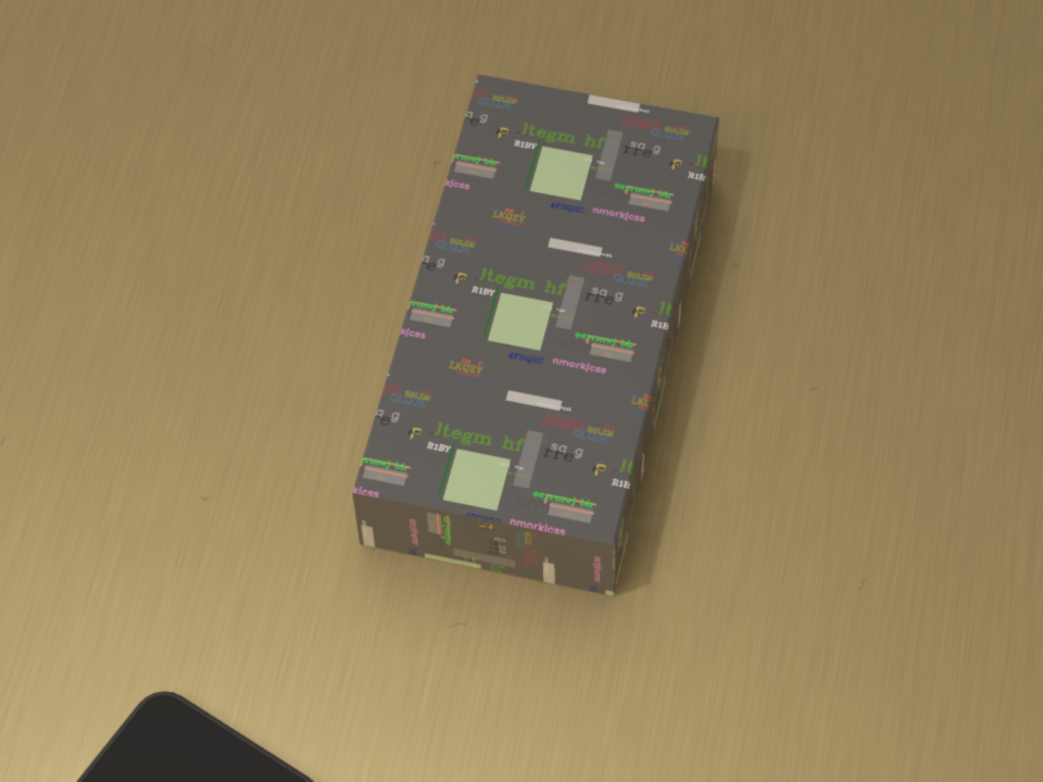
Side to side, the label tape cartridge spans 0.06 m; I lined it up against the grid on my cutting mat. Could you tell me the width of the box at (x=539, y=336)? 0.09 m
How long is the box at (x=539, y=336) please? 0.18 m
